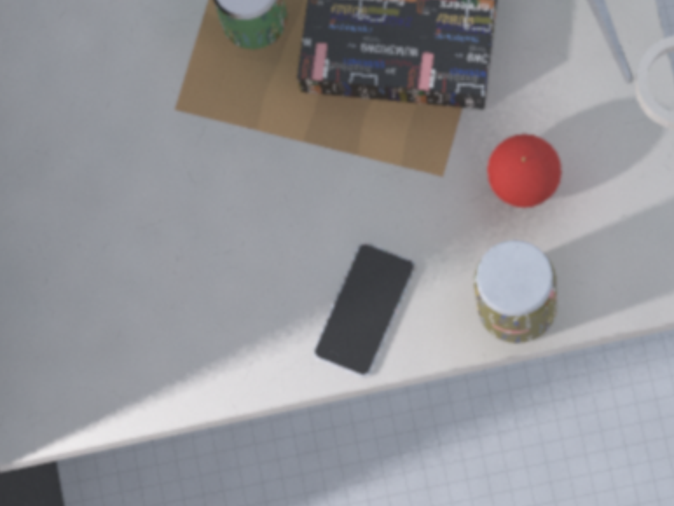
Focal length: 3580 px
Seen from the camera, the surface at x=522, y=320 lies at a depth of 12.3 feet.
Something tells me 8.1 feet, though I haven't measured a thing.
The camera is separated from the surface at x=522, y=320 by 12.3 feet.
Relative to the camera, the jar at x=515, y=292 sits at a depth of 12.3 feet.
